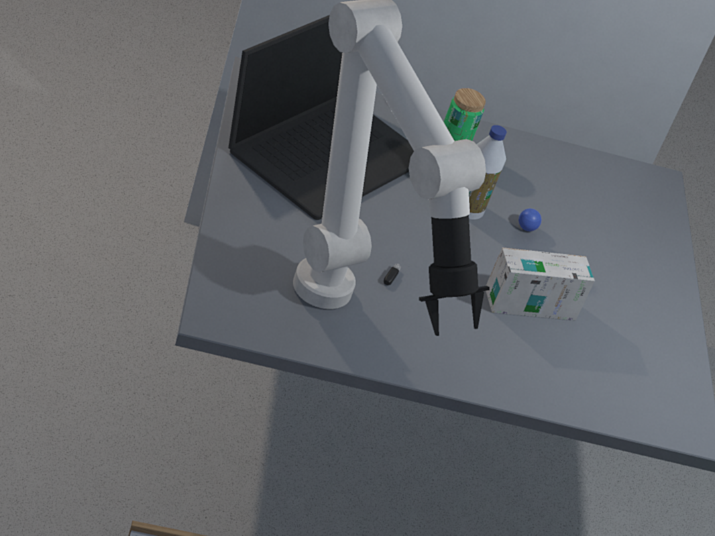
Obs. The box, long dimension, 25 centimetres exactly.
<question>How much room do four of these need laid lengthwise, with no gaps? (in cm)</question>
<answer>100 centimetres.</answer>
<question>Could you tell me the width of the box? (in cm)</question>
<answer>Approximately 16 centimetres.</answer>
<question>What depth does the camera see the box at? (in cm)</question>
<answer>Approximately 417 centimetres.</answer>
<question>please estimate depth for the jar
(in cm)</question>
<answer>Approximately 455 centimetres.</answer>
